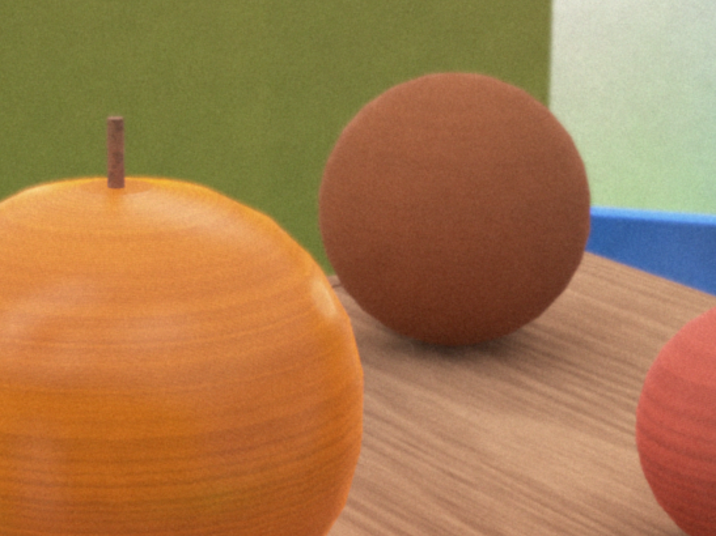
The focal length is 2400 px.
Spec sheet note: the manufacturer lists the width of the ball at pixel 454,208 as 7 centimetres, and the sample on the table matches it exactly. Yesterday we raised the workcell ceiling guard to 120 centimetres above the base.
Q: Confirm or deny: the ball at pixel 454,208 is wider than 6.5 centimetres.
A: Yep
